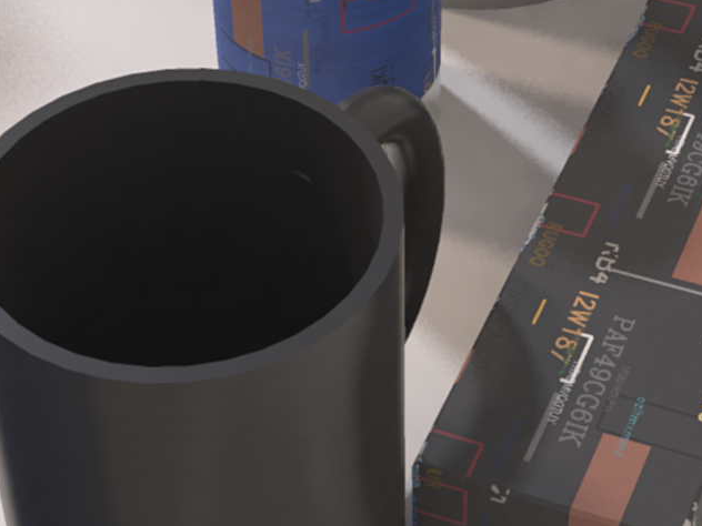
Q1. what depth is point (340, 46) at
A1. 46.6 cm or so.

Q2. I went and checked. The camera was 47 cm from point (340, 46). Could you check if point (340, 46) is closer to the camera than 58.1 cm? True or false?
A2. true

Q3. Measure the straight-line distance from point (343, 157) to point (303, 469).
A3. Straight line: 5.2 cm.

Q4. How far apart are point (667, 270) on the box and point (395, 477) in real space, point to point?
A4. I get 8 cm.

